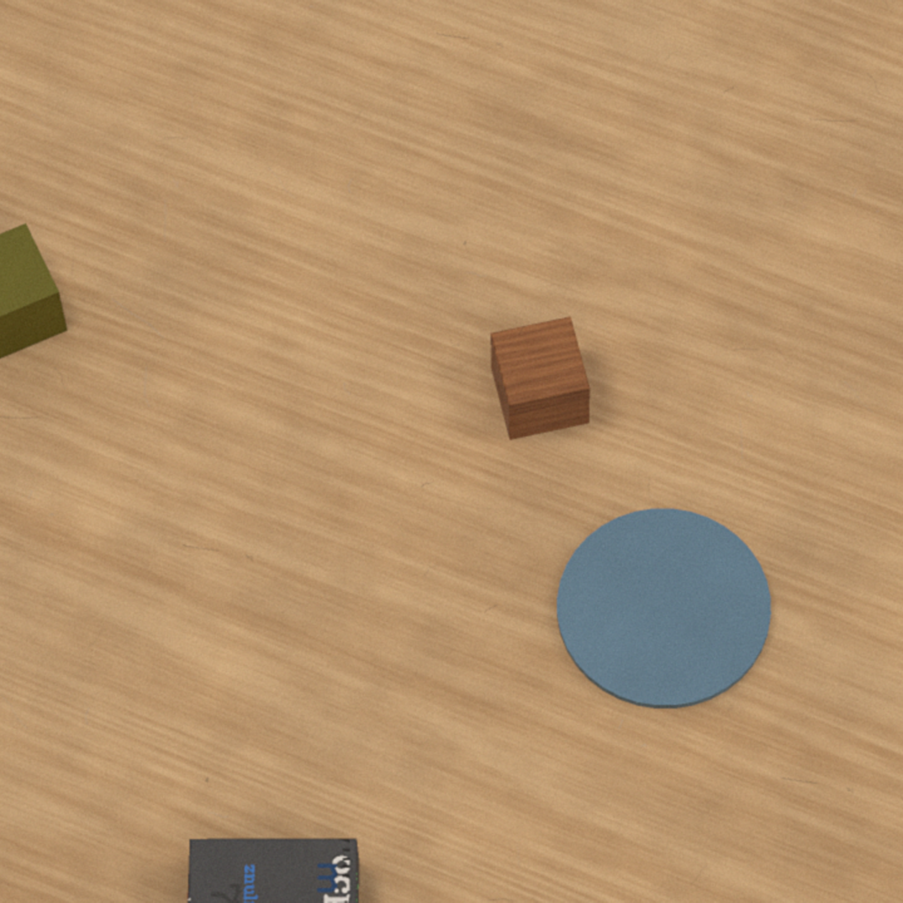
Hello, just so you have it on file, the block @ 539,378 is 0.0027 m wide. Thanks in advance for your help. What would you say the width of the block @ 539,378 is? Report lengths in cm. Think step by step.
0.0027 m can't be right, so I'll go by the picture.
Depth ≈ 178.7 cm
Edge pixels: (496, 387), (583, 368)
Span in the image = √((583 - 496)² + (387 - 368)²) = 89 px
Focal length ≈ 4320 px
Actual span = depth × span in the image / focal length = 178.7 × 89 / 4320 = 3.7 cm
